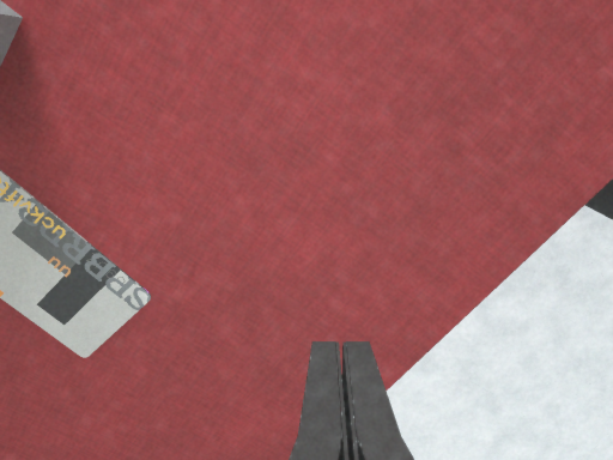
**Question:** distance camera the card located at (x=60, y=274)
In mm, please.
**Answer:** Approx. 174 mm.

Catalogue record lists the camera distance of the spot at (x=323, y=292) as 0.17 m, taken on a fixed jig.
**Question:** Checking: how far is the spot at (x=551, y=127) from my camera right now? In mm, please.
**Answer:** Approx. 140 mm.

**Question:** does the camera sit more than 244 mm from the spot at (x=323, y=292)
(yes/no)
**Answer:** No.

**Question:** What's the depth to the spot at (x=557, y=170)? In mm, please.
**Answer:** Approx. 146 mm.

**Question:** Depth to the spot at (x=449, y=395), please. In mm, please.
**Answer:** Approx. 1007 mm.

